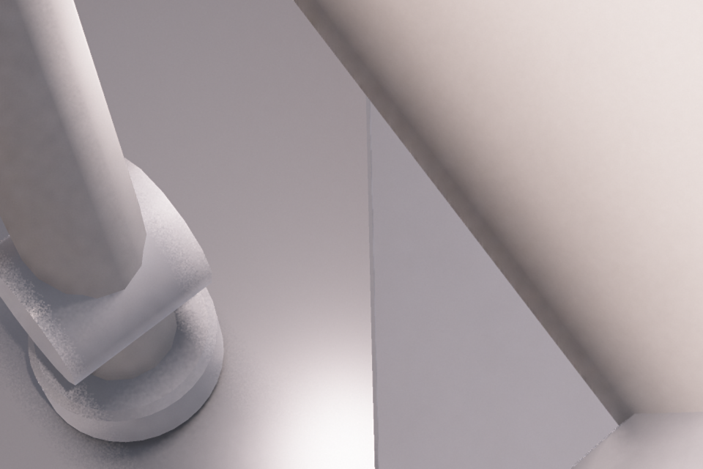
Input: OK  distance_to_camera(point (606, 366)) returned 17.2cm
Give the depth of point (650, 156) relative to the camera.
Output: approx. 15.7cm
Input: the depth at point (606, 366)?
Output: 17.2cm
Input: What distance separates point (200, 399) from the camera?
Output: approx. 72.3cm
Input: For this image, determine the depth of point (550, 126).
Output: approx. 16.1cm
